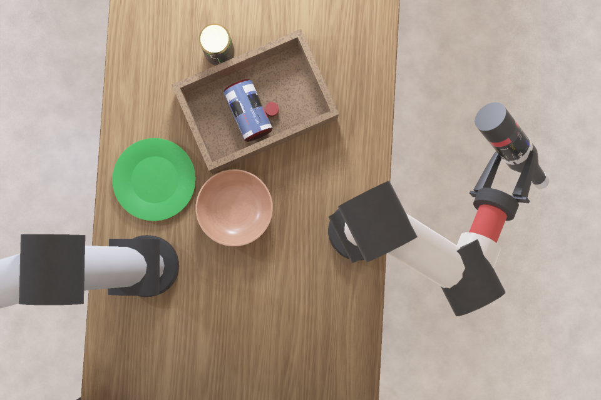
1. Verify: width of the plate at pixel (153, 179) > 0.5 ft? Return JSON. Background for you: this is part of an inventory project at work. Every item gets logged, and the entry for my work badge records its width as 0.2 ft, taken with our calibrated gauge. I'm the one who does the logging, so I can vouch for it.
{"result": true}
